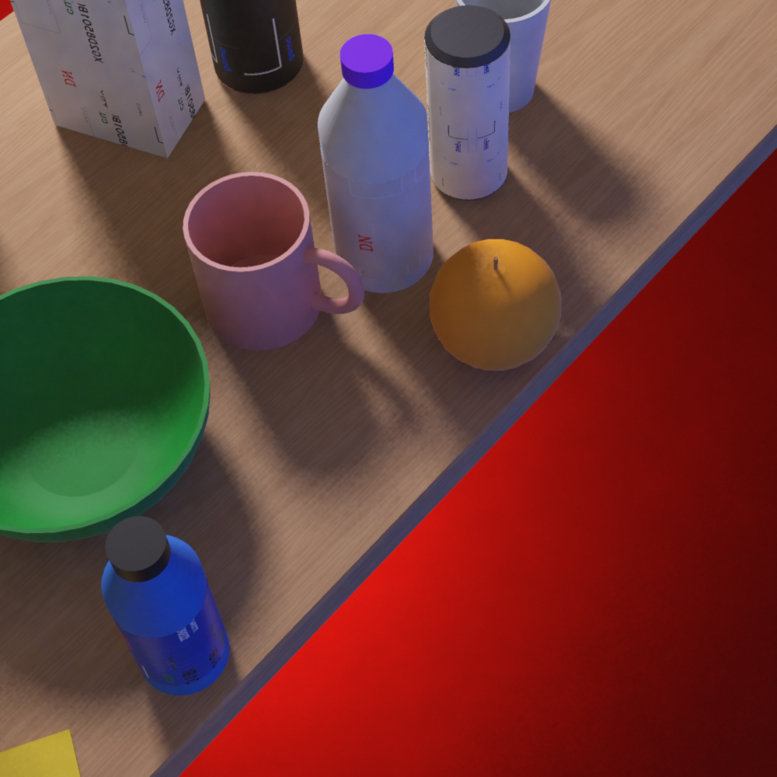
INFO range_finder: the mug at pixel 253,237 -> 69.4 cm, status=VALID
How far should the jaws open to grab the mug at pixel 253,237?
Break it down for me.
Depth = 69.4 cm, as given
Edges: (198, 289), (311, 232)
Span in pixels = √((311 − 198)² + (289 − 232)²) = 127 px
Focal length ≈ 1470 px
Physical span = depth × span in pixels / focal length = 69.4 × 127 / 1470 = 6.0 cm
